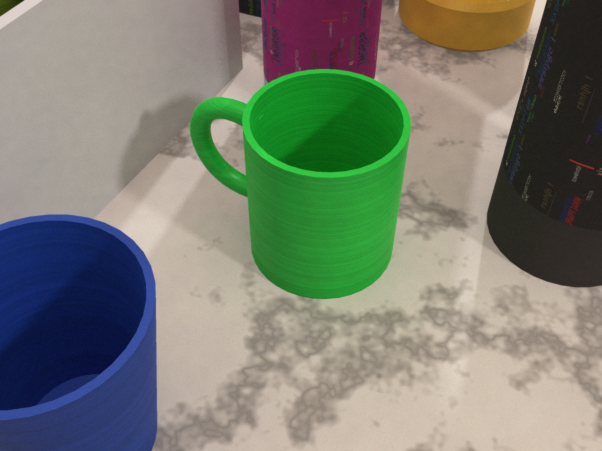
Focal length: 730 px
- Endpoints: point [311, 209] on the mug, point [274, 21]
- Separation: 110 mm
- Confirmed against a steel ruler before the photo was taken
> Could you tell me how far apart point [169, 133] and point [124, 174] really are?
about 33 mm
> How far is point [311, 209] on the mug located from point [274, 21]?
110 mm
